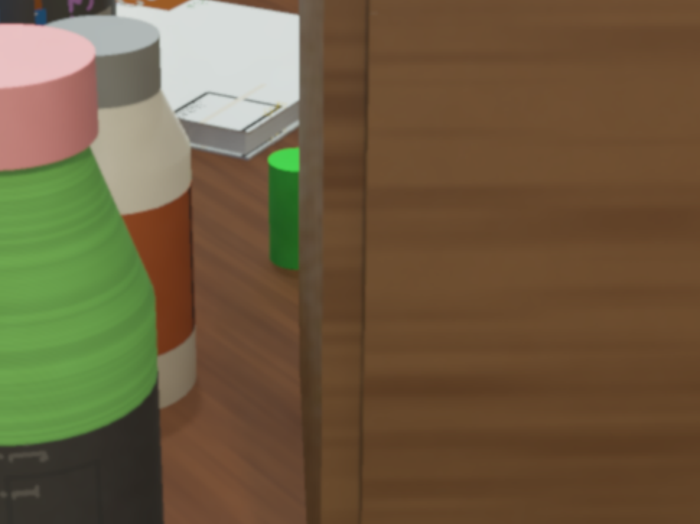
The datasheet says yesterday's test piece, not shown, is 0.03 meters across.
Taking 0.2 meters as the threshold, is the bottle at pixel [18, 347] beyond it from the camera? Yes.
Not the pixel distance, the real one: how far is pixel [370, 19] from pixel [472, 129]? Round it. 0.02 meters.
